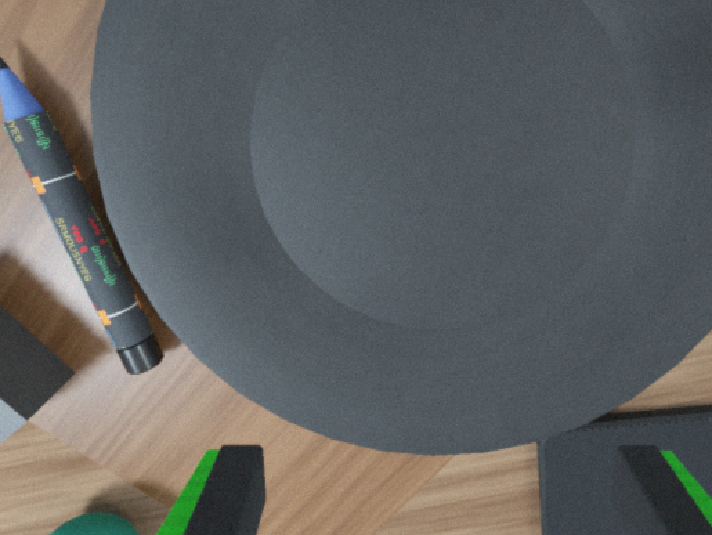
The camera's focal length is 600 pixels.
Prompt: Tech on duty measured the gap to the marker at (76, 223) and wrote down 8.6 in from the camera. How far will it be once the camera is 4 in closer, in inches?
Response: 4.6 in

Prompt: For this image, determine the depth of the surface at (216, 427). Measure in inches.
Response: 10.3 in

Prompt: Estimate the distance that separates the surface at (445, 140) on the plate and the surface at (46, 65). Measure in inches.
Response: 5.5 in

